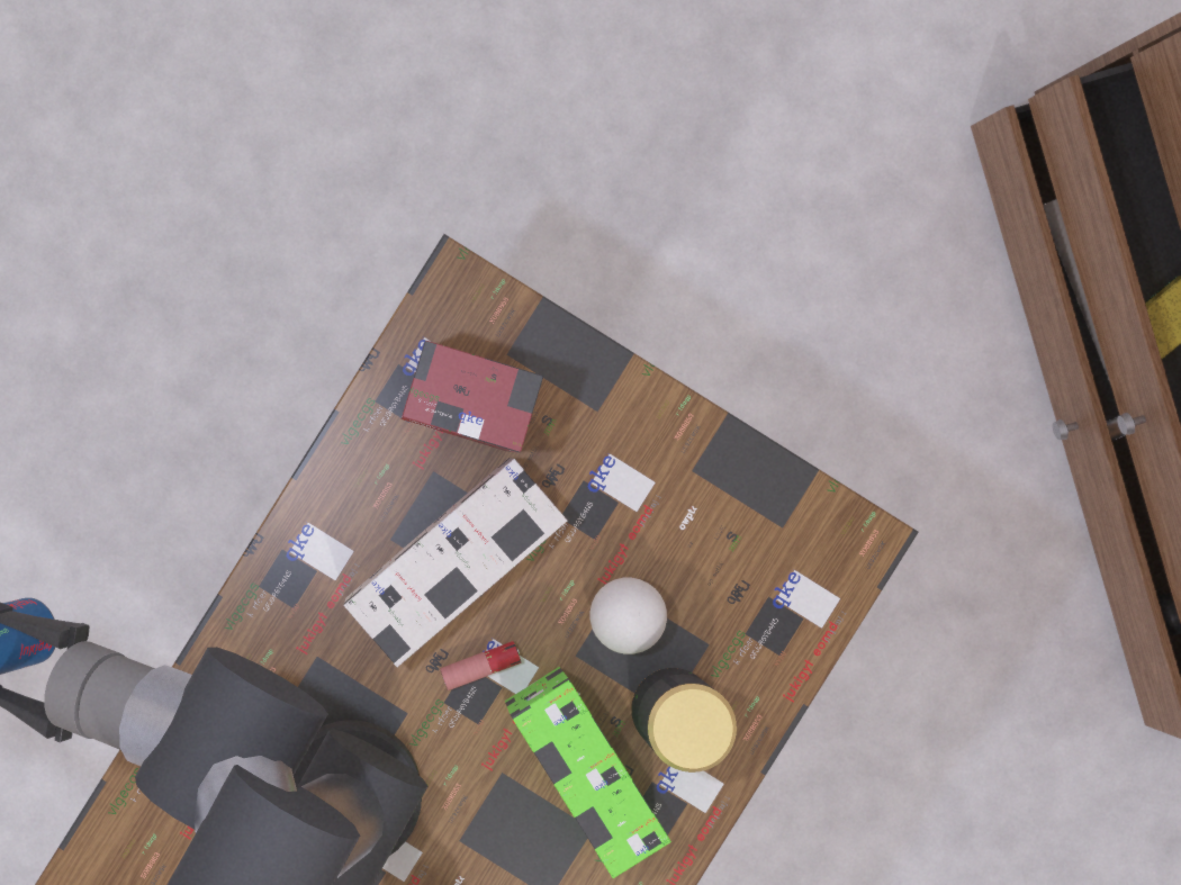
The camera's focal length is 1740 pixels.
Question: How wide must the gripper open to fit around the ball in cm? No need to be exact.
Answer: 6

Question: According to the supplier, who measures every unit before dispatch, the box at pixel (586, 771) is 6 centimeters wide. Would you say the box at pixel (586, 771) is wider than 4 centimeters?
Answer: yes

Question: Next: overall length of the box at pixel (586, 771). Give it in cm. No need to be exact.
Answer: 18

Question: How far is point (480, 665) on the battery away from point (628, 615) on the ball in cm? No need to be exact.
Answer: 15

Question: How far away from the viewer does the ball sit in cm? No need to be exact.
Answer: 157

